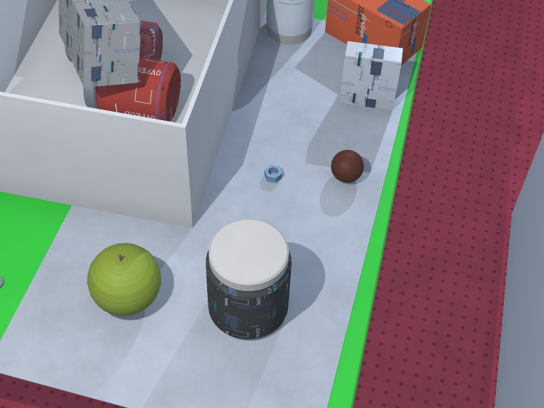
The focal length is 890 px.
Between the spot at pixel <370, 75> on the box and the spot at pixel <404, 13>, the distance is 4.3 inches.
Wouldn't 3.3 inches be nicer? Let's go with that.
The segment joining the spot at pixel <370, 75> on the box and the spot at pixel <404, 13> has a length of 4.3 inches.
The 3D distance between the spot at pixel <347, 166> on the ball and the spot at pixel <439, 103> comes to 42.3 inches.
